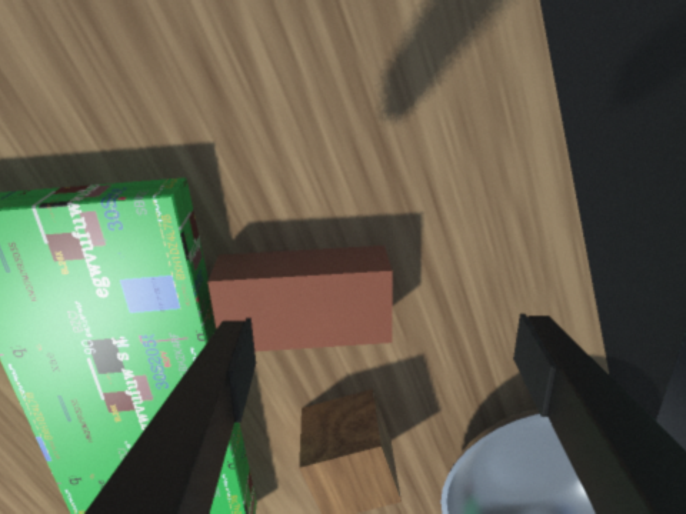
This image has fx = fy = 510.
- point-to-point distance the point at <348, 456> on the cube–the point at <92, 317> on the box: 12.6 cm
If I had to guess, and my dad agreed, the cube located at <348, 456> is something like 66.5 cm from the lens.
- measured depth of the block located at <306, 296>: 21.1 cm
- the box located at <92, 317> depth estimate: 21.3 cm
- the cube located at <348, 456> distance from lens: 23.3 cm
